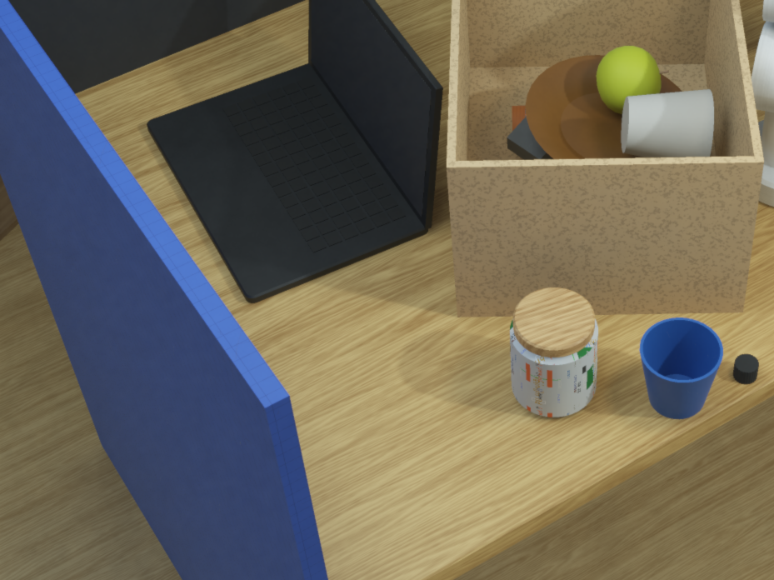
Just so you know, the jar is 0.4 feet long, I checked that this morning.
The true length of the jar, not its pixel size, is 0.4 feet.
